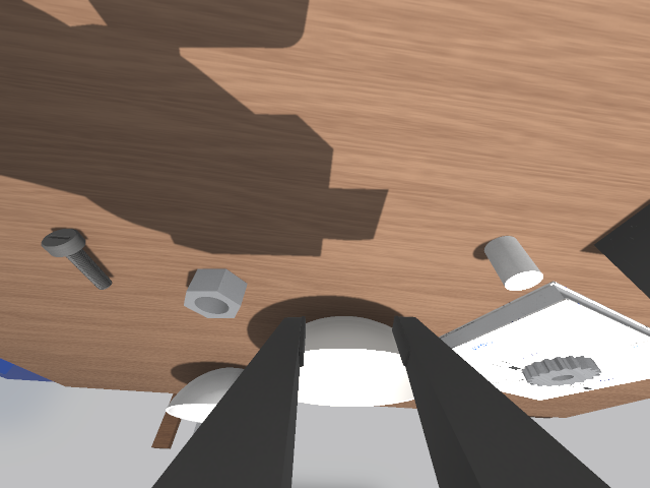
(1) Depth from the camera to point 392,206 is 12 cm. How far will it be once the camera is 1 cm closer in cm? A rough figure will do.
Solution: 11 cm.
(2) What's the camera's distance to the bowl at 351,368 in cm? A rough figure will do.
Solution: About 25 cm.
